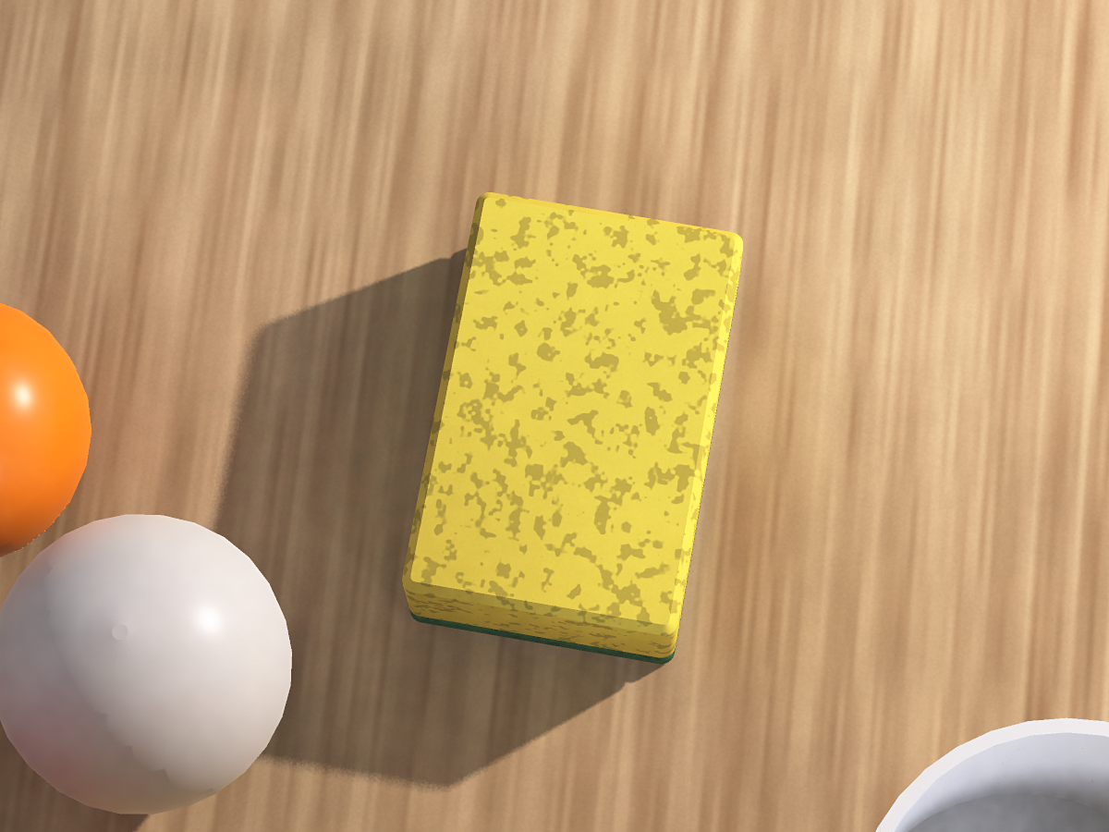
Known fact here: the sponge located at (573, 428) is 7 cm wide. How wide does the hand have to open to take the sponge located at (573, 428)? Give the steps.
Physical size = 7.0 cm, as given
No estimate is needed, so the answer is 7.0 cm.
